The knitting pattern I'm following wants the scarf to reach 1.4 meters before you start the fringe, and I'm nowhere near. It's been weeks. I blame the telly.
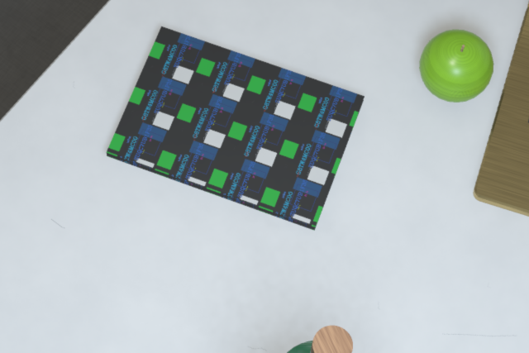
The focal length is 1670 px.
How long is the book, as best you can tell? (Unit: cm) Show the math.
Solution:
Distance from the camera ≈ 161.7 cm
Endpoints: (134, 89), (339, 163)
Apparent size = sqrt((339 - 134)^2 + (163 - 89)^2) = 218 px
True size = distance from the camera * apparent size / focal length = 161.7 * 218 / 1670 = 21.1 cm
